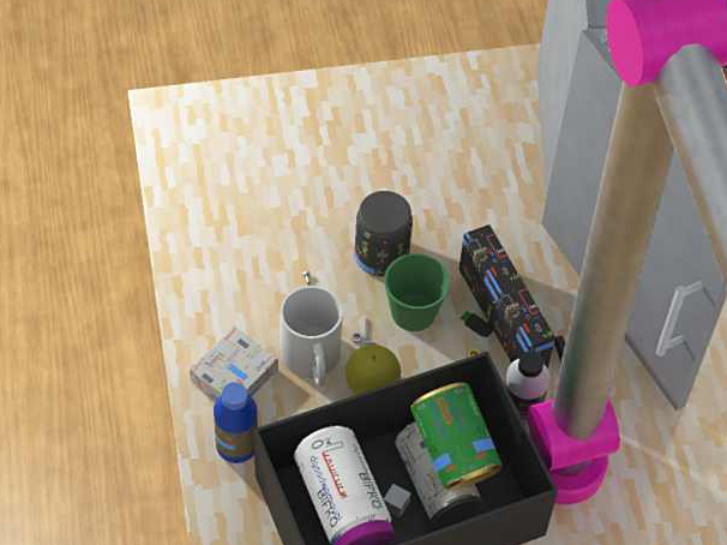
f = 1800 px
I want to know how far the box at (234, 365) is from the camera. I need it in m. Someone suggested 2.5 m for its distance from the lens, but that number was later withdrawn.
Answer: 2.25
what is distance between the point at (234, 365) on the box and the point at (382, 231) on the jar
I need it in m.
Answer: 0.25
